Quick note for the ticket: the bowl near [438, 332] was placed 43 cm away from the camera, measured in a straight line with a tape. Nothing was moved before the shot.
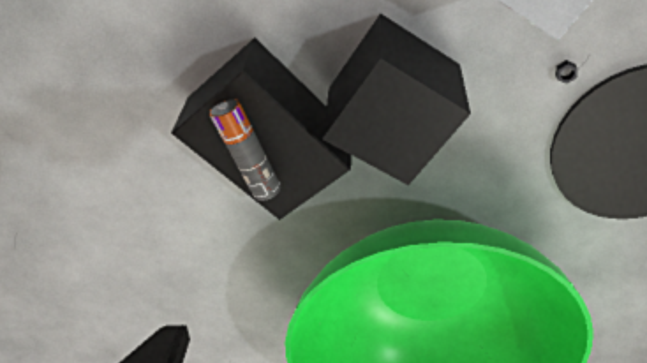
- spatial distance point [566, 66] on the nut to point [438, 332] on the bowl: 20.7 cm
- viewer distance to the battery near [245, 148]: 29.6 cm
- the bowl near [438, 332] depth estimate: 43 cm
